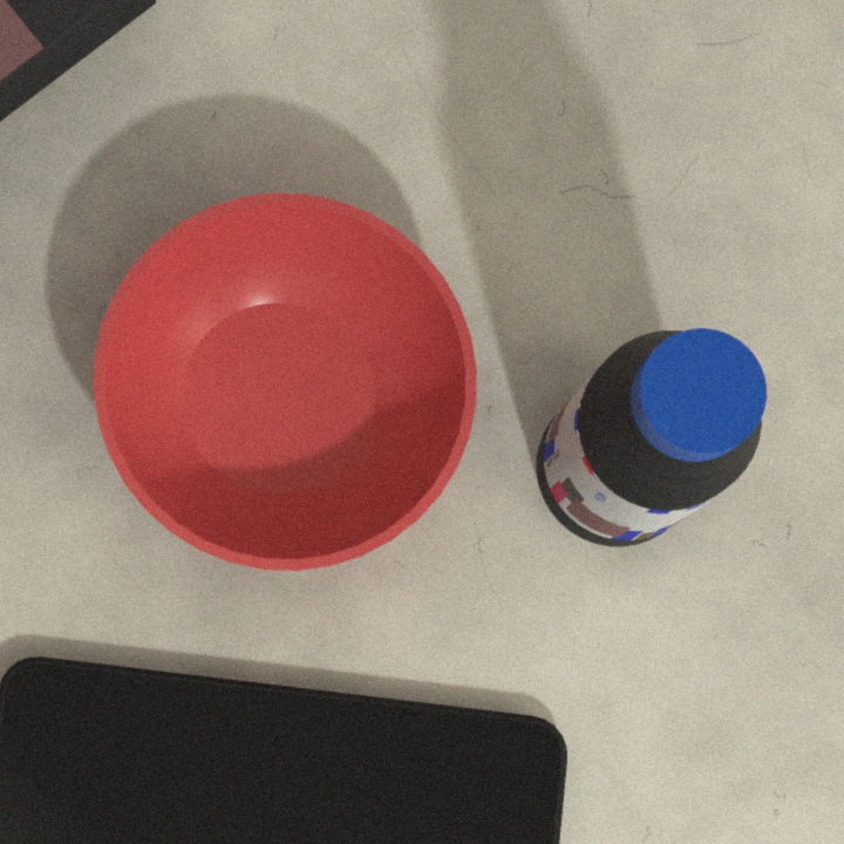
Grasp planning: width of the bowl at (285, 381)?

101 mm.

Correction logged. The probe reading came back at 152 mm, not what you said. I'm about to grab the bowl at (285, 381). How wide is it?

152 mm.

